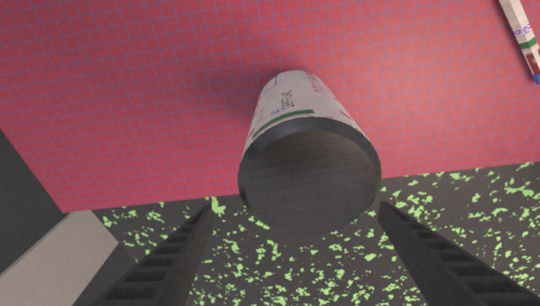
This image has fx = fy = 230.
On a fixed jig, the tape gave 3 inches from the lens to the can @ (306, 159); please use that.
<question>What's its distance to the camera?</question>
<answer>3 inches.</answer>
